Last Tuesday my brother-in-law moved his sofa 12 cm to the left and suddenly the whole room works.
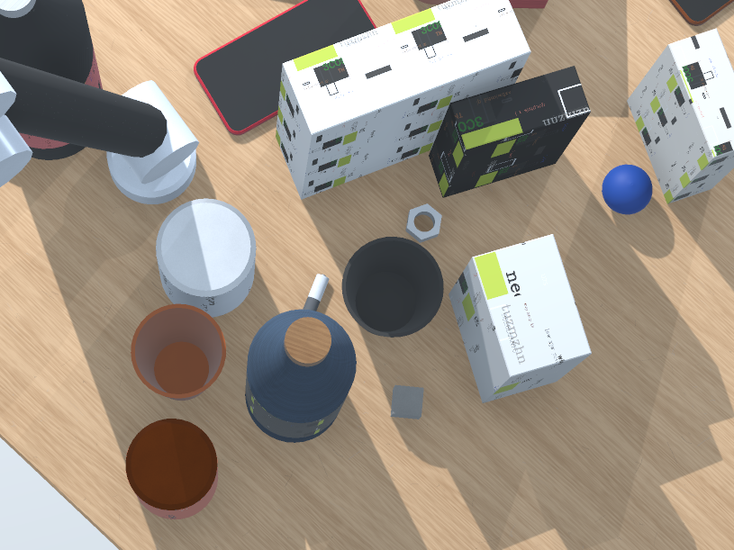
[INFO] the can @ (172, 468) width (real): 7 cm.
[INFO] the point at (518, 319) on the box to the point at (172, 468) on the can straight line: 27 cm.
